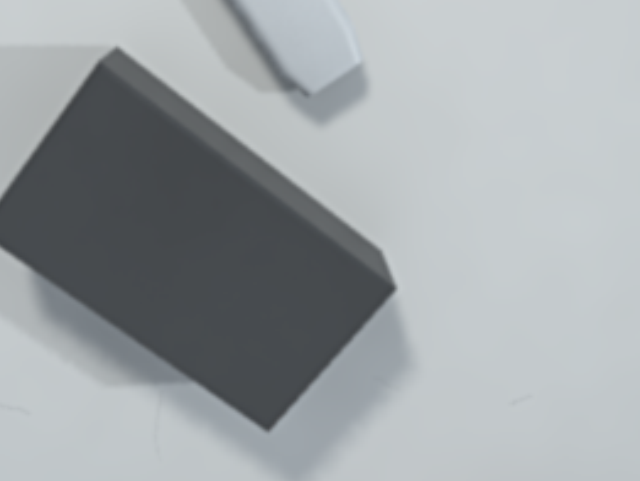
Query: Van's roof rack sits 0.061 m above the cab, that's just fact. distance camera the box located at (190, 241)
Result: around 0.154 m
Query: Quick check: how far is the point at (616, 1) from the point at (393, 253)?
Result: around 0.062 m
